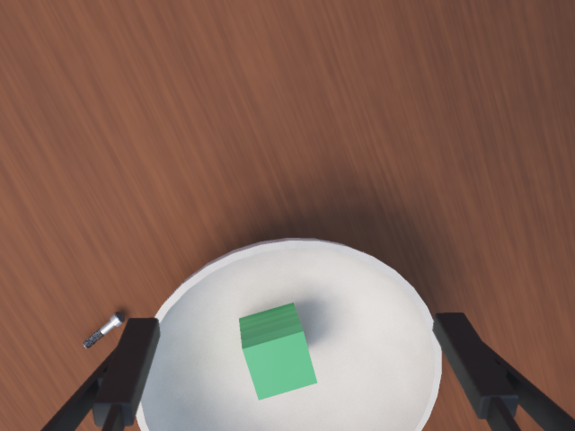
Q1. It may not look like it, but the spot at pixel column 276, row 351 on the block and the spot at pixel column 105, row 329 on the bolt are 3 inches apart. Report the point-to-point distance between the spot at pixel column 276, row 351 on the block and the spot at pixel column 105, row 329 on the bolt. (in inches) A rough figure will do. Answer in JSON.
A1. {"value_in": 3}

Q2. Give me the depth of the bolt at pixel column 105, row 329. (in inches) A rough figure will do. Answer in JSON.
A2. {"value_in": 9}

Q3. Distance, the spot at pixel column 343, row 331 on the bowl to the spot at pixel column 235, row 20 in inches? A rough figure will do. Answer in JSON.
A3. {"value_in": 6}

